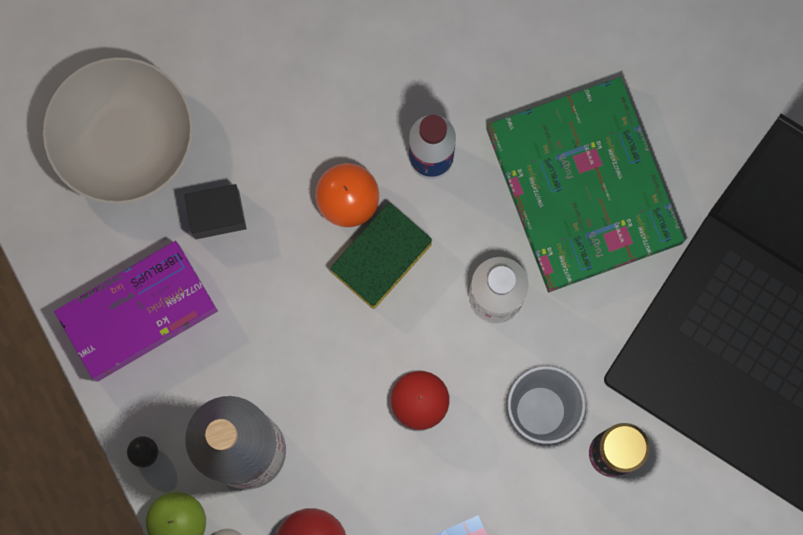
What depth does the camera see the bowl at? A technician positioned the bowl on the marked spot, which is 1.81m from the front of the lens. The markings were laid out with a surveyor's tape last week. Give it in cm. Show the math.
Distance from the camera ≈ 181.0 cm (from the question)
Answer: 181.0 cm
